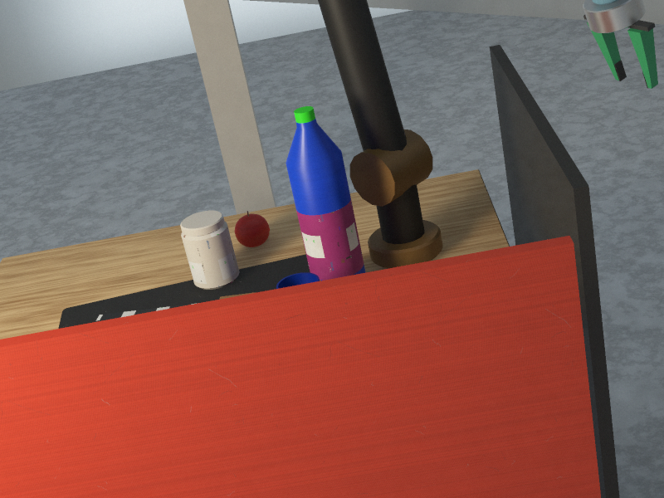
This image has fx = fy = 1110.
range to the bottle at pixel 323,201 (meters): 1.7
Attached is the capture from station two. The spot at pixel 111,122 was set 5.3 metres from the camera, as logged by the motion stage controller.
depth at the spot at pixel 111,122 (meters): 5.3
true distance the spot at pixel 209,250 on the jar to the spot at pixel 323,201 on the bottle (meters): 0.3
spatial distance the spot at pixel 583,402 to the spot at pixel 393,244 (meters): 0.6
